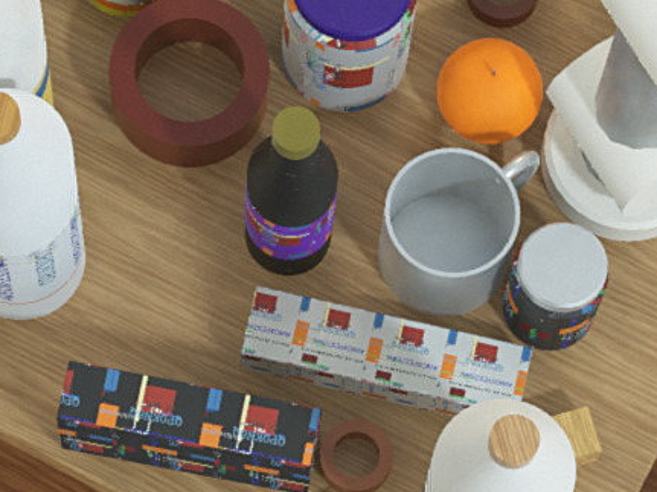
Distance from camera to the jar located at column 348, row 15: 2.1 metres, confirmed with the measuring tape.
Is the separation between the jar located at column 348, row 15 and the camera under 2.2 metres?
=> yes
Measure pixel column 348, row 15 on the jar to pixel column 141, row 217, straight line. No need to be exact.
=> approx. 0.2 metres
